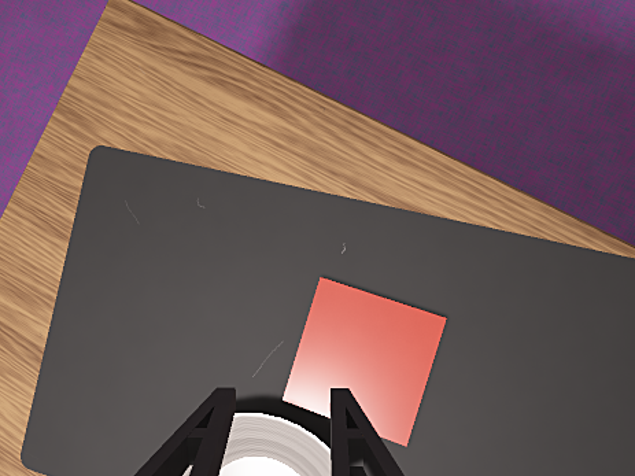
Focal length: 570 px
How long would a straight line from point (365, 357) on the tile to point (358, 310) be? 3.3 centimeters
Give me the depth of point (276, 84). 42.3 centimeters
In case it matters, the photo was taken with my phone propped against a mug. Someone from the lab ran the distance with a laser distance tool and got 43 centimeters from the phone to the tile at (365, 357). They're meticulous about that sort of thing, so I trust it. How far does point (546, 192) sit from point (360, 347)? 80.6 centimeters
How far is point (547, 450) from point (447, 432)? 7 centimeters
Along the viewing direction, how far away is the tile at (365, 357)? 43 centimeters
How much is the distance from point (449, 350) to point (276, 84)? 24.6 centimeters
